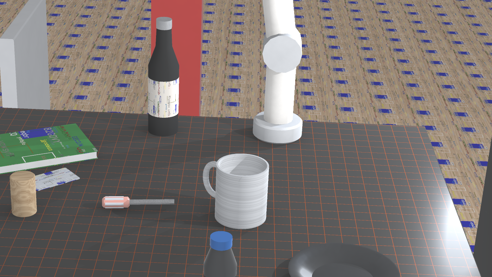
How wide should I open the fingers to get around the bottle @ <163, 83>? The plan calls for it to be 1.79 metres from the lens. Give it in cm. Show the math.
Depth ≈ 192.1 cm
Opposite edges: (148, 76), (179, 76)
Apparent span = 179 - 148 = 31 px
Focal length ≈ 990 px
True span = depth × apparent span / focal length = 192.1 × 31 / 990 = 6.0 cm
